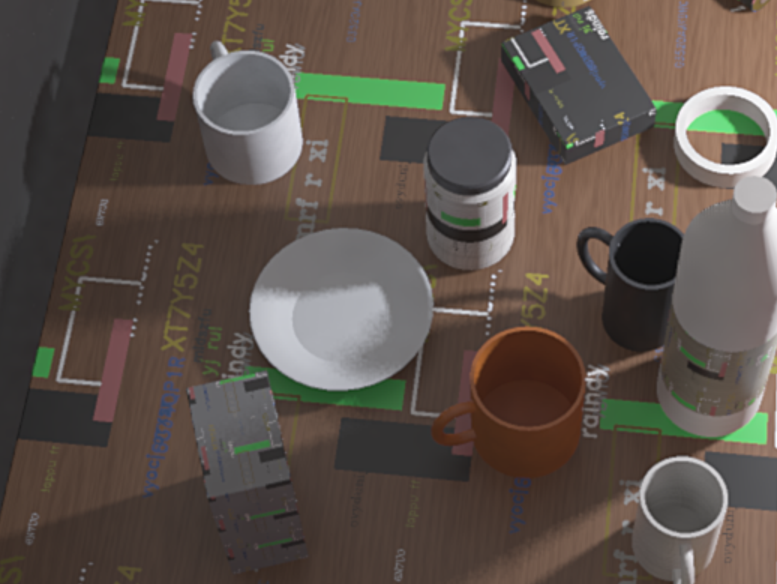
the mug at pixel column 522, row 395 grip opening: 0.1 m
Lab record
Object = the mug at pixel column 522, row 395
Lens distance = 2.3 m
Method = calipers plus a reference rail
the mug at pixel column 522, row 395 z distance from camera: 2.3 m
